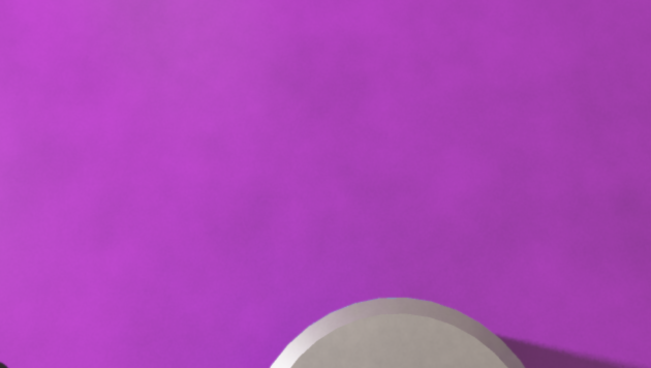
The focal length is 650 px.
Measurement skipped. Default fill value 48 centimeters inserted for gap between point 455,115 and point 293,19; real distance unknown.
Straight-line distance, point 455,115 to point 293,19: 9 centimeters.
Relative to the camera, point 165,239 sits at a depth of 28 centimeters.
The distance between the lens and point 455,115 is 28 centimeters.
